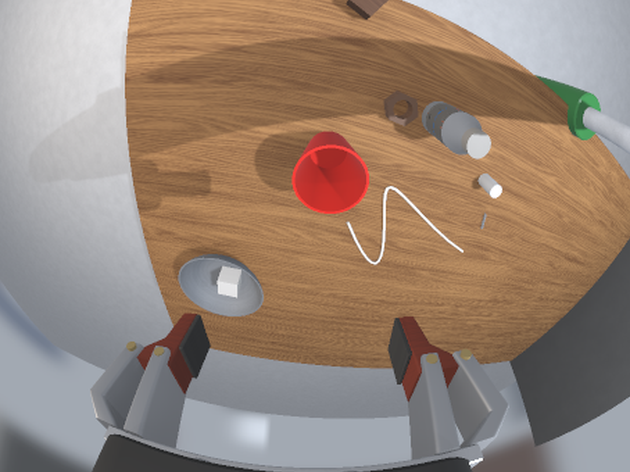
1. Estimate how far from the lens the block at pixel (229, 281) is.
45 centimeters
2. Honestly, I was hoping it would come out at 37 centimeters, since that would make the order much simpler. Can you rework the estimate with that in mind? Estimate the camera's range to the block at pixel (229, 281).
45 centimeters
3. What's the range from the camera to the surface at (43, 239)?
131 centimeters
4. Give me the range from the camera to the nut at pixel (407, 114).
29 centimeters
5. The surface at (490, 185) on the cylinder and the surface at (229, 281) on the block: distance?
46 centimeters
